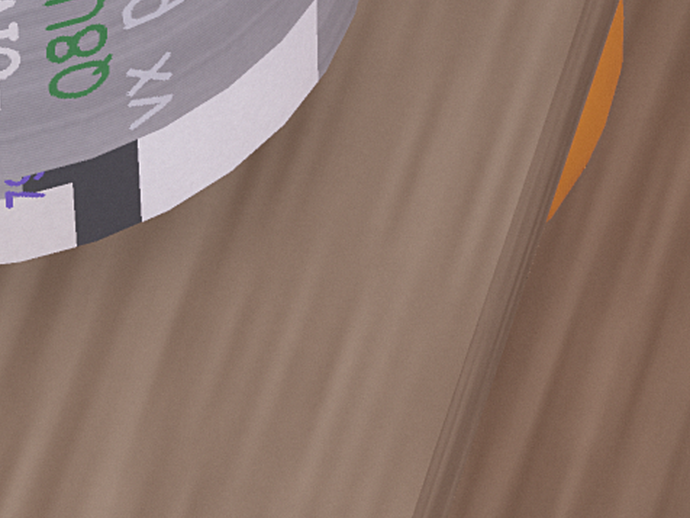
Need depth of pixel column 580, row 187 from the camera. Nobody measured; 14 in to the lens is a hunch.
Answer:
36.4 in
